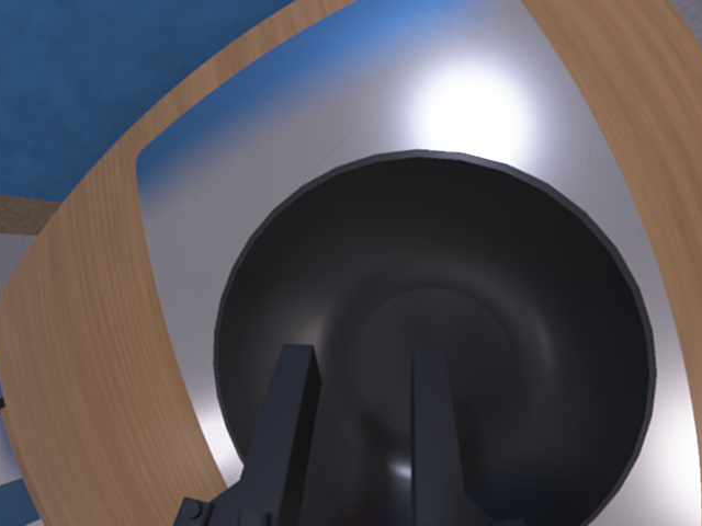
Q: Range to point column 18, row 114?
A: 43 cm
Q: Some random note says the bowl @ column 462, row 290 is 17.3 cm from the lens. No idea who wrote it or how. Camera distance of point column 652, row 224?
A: 13.6 cm
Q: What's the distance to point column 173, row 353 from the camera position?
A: 24.7 cm
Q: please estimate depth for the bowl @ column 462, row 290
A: 16.7 cm
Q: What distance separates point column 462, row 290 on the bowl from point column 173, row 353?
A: 20.1 cm
